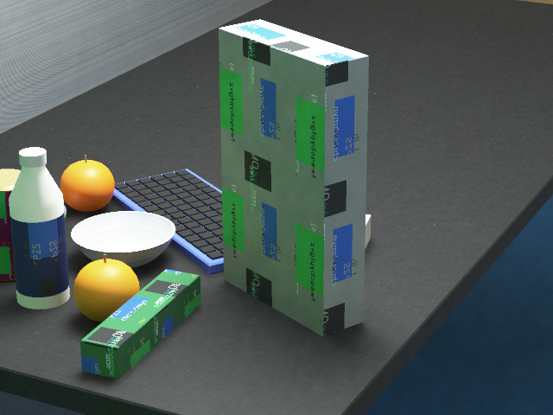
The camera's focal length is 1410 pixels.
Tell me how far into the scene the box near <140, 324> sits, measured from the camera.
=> 4.9 feet
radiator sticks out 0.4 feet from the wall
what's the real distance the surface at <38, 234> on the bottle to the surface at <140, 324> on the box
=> 0.6 feet
